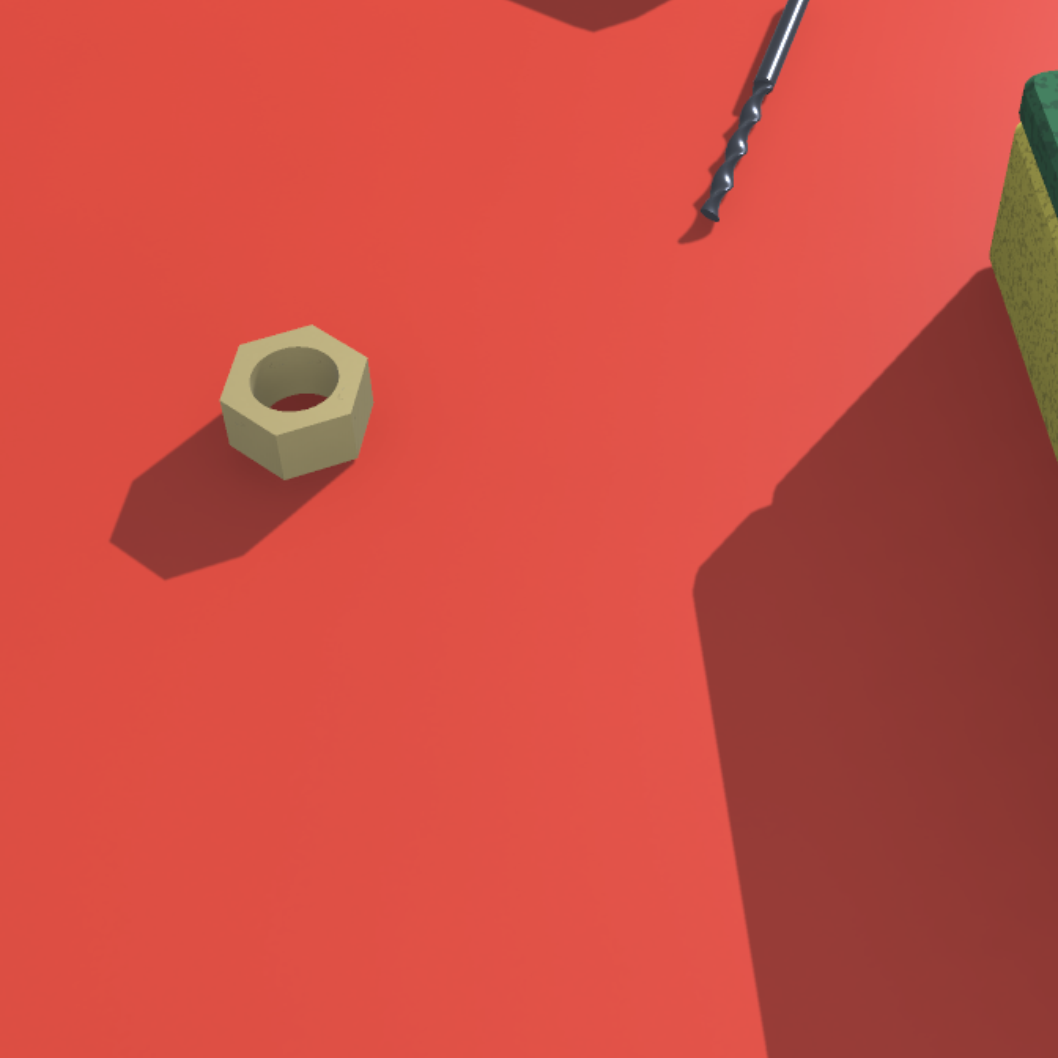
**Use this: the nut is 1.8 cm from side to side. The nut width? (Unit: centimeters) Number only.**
1.8

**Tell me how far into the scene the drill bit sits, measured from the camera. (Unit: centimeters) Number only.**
27.5

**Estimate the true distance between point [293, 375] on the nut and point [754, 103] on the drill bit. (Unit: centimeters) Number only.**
8.2

